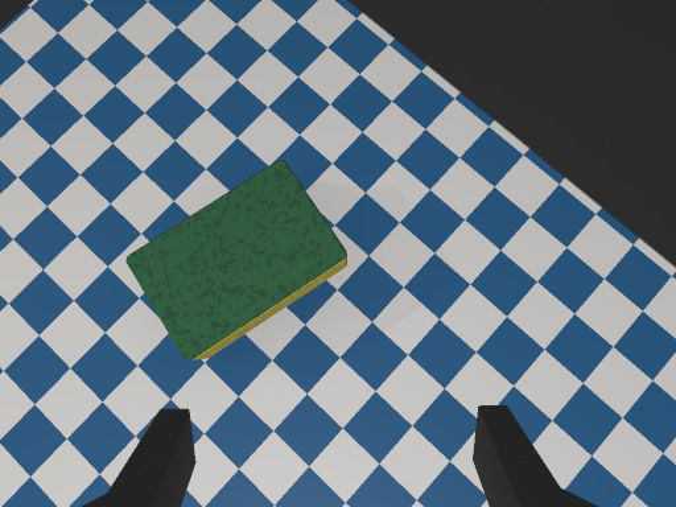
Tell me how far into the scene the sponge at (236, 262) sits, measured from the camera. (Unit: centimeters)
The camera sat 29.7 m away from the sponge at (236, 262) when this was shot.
It looks closer to 29.7 centimetres, so I'd double-check that 29.7 m.
